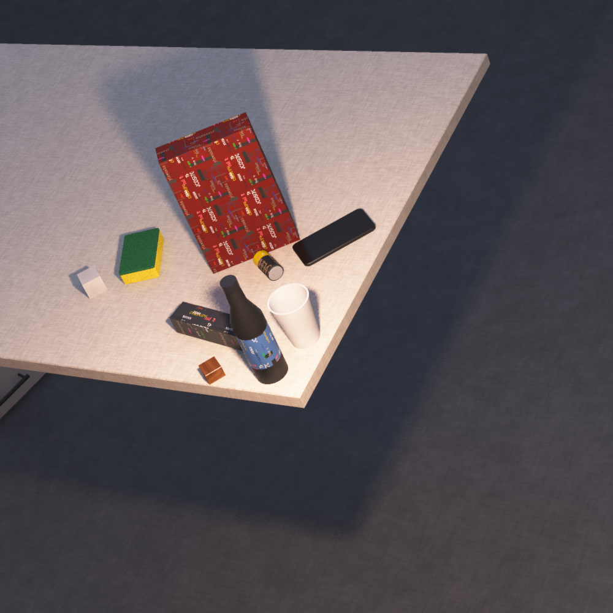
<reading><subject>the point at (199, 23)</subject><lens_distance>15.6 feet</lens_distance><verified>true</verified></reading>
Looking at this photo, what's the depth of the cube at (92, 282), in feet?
The camera is separated from the cube at (92, 282) by 9.5 feet.

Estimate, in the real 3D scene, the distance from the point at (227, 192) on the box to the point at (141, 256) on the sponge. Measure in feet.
The Euclidean distance from the point at (227, 192) on the box to the point at (141, 256) on the sponge measures 0.7 feet.

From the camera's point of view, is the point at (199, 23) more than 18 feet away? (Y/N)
N.

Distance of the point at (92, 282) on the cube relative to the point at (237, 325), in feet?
The distance from the point at (92, 282) on the cube to the point at (237, 325) is 1.4 feet.

